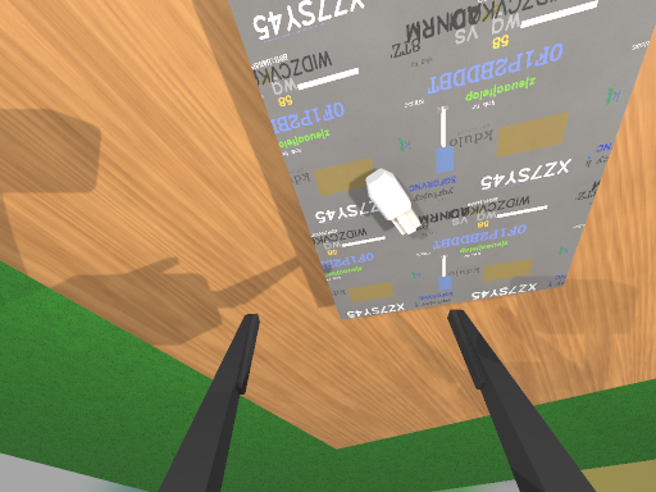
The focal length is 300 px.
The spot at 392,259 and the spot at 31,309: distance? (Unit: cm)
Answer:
205.7
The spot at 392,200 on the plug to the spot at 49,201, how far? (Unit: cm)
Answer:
22
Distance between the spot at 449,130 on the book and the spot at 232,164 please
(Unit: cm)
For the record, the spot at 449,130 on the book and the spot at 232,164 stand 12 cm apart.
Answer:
12
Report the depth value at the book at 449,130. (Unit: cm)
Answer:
14.1
